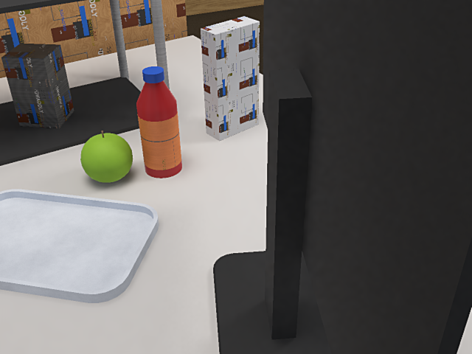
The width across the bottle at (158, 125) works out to 56 mm.
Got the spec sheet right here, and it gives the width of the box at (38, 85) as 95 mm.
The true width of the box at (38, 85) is 95 mm.
